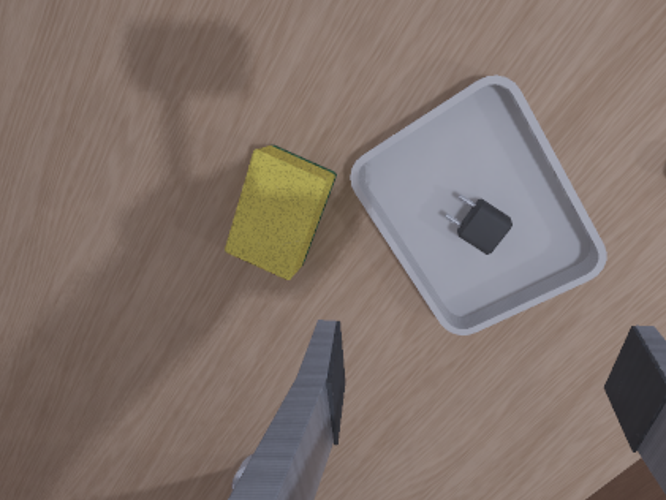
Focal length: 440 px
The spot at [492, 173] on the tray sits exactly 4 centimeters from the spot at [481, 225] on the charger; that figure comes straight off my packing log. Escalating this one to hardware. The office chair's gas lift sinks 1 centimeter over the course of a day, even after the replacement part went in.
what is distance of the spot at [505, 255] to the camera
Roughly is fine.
32 centimeters
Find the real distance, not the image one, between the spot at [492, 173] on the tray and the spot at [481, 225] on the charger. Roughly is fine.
4 centimeters
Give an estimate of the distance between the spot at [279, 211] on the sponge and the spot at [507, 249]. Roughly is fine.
17 centimeters
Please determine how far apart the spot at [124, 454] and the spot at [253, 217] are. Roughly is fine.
35 centimeters
